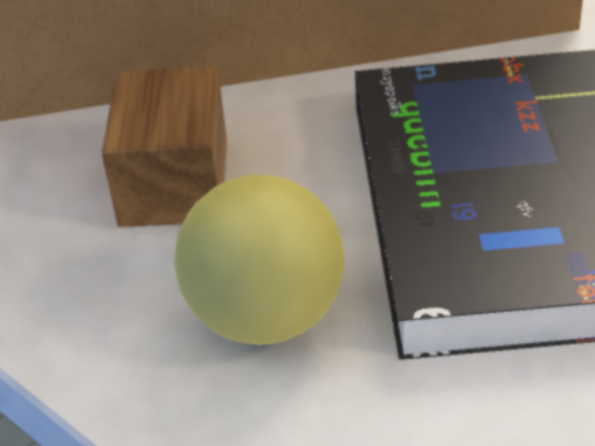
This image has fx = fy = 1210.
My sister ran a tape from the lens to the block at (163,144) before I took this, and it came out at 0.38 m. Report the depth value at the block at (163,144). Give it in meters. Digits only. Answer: 0.38
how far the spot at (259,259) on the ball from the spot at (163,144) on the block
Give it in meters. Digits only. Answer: 0.071
